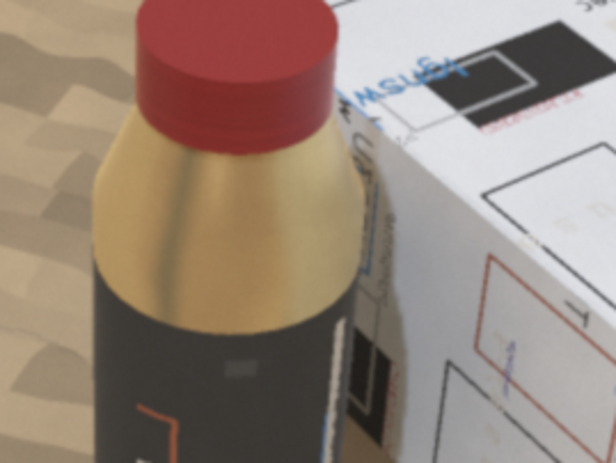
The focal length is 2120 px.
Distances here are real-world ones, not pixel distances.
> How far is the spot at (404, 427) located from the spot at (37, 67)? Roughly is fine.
6 inches or so.
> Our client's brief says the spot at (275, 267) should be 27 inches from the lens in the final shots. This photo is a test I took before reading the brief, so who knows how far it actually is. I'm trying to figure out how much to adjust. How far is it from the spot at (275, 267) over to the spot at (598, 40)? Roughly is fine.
Estimated: 4 inches.
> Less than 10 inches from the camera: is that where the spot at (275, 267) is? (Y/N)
N
